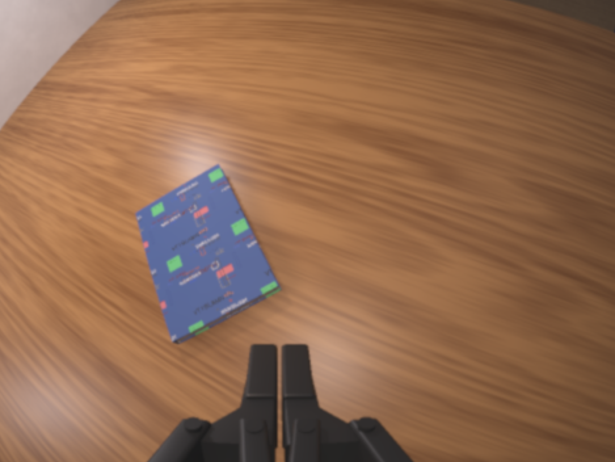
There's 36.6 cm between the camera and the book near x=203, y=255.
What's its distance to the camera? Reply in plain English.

Based on your figure, 36.6 cm.

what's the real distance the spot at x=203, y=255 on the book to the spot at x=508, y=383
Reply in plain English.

Straight line: 30.1 cm.

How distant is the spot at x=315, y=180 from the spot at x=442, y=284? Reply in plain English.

Straight line: 16.6 cm.

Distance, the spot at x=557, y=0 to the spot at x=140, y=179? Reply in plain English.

It comes to 228.8 cm.

